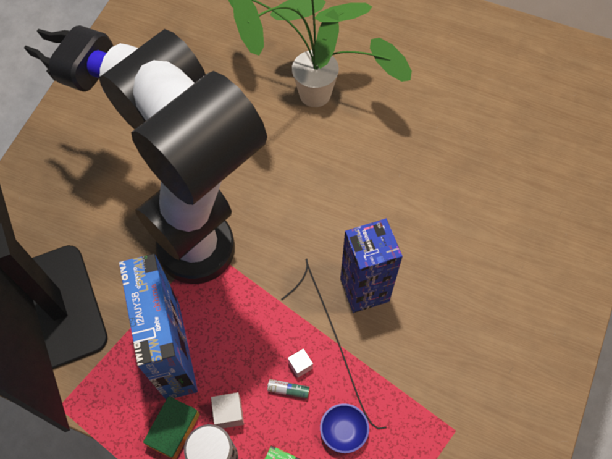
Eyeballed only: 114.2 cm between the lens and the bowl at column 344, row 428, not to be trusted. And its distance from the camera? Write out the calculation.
Real size ≈ 8.0 cm
Edge pixels: (323, 439), (366, 417)
Size in pixels = √((366 − 323)² + (439 − 417)²) = 48 px
Focal length ≈ 720 px
Distance = focal length × real size ÷ size in pixels = 720 × 8.0 ÷ 48 = 120.0 cm
